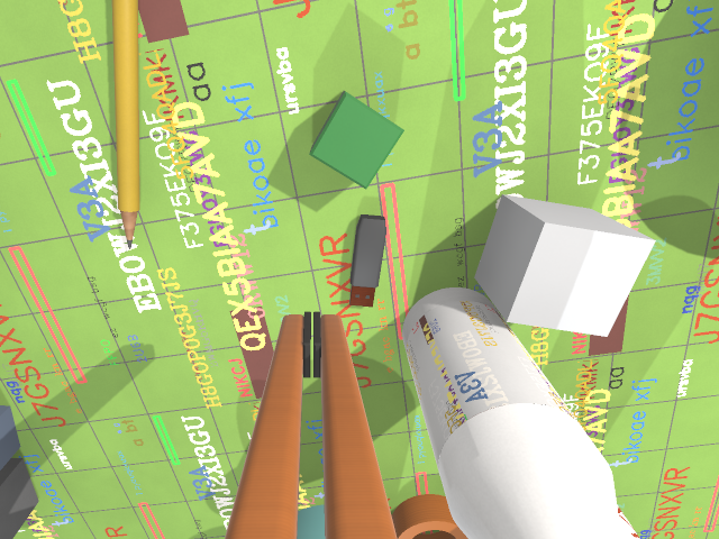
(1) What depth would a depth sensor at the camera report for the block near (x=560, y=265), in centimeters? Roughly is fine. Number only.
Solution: 17
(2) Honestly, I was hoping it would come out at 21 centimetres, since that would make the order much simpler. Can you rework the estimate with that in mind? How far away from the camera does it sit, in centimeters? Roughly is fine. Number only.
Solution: 17
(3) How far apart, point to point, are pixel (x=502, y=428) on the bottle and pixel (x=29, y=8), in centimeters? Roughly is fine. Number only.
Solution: 24
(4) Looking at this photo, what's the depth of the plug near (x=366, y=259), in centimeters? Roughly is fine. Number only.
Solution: 21
